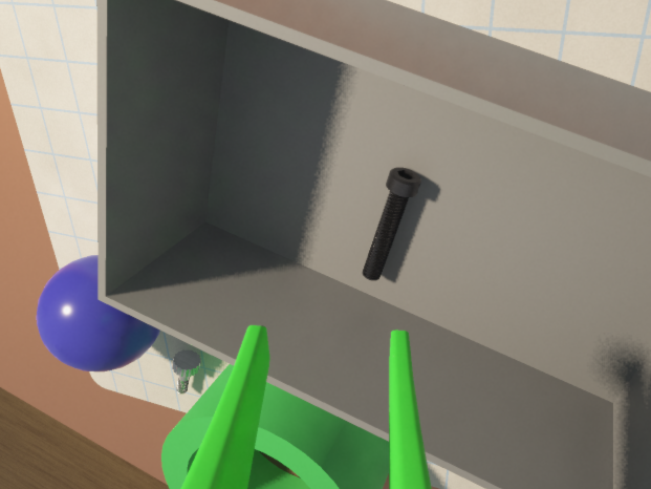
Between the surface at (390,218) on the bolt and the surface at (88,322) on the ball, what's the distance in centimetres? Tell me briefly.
About 14.3 cm apart.
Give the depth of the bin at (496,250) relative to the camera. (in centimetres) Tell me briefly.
Depth: 22.2 cm.
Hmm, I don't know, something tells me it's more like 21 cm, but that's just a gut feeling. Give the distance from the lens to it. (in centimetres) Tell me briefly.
Estimated at 22.2 cm.
